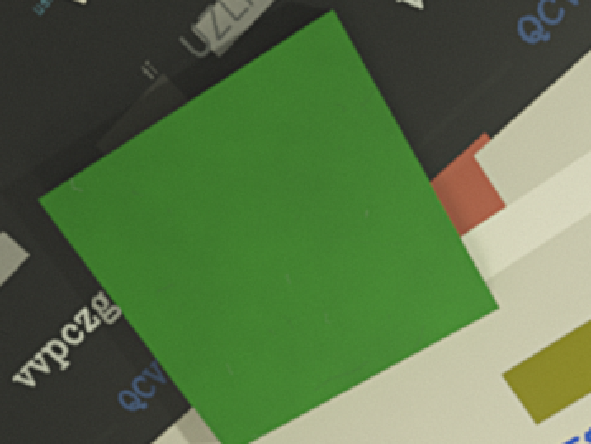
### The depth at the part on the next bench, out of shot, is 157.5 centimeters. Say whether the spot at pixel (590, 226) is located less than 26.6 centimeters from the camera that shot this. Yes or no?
Yes

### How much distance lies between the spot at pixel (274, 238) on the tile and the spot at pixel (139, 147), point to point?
4.6 centimeters

